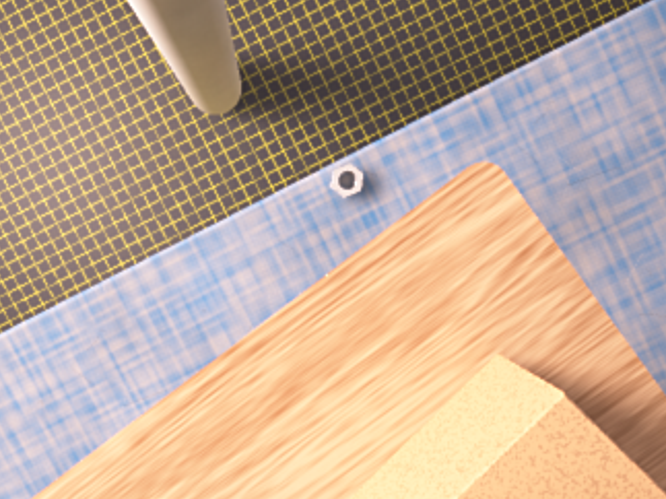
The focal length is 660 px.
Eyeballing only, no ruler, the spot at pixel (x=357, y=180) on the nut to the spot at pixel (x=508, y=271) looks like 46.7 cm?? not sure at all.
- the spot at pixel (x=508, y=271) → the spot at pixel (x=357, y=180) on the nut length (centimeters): 8.1
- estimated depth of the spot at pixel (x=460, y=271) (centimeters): 31.1
